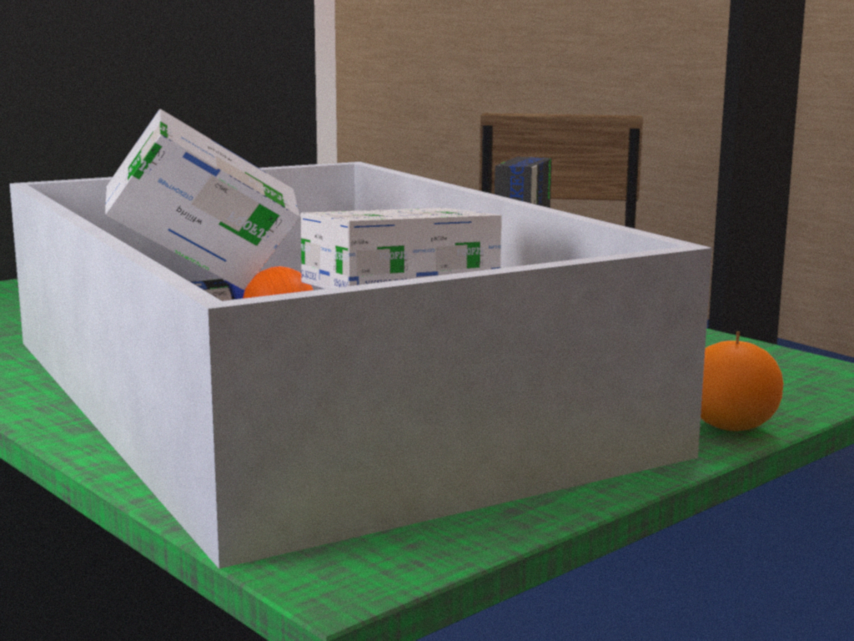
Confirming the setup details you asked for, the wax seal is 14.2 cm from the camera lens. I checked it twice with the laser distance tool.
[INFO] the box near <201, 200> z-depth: 117.5 cm.
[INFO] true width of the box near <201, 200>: 11.7 cm.
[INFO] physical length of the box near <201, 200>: 17.3 cm.
